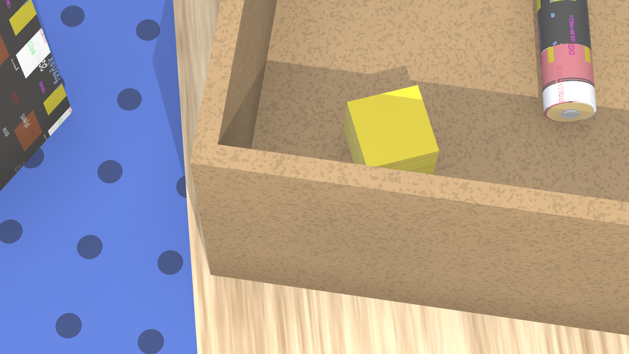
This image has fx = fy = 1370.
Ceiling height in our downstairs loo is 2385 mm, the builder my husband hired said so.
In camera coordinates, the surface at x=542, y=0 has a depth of 566 mm.
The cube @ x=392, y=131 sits 529 mm from the camera.
